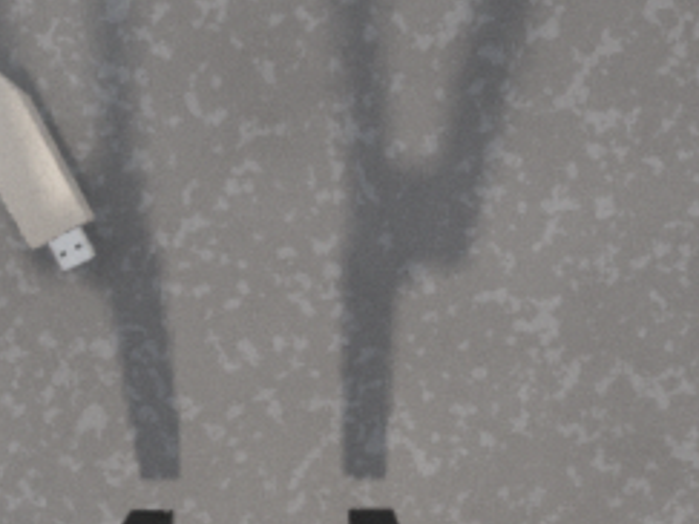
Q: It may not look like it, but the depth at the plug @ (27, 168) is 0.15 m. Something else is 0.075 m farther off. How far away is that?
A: 0.225 m.
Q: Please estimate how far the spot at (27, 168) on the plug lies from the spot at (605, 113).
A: 0.119 m.
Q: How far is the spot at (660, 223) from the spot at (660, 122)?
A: 0.021 m.
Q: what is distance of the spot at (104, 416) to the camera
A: 0.163 m.
